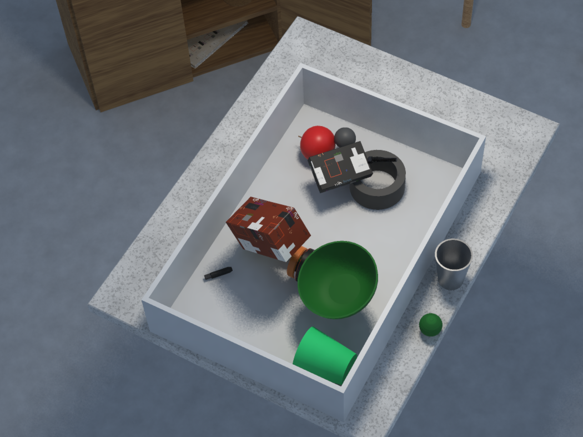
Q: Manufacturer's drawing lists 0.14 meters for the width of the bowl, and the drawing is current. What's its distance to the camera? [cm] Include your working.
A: Physical size = 14.0 cm, as given
Edges: (297, 279), (377, 279)
Size in the image = 377 - 297 = 80 px
Focal length ~ 1330 px
Depth = focal length * physical size / size in the image = 1330 * 14.0 / 80 = 232.8 cm
